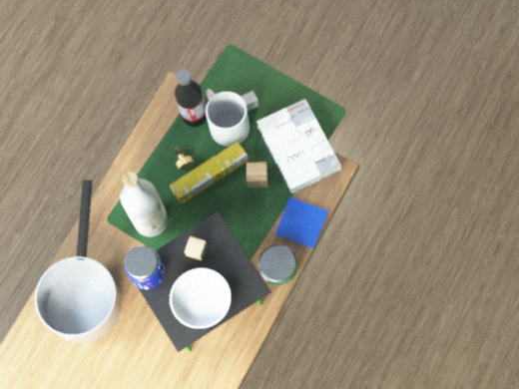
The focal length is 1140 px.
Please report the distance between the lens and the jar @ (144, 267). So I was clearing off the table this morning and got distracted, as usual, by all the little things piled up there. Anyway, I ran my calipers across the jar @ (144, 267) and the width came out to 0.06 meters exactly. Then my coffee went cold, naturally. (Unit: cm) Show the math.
True size ~ 6.0 cm (given)
Endpoints: (129, 276), (159, 258)
Size in the image = sqrt((159 - 129)**2 + (276 - 258)**2) = 35 px
Distance = focal length * true size / size in the image = 1140 * 6.0 / 35 = 195.4 cm
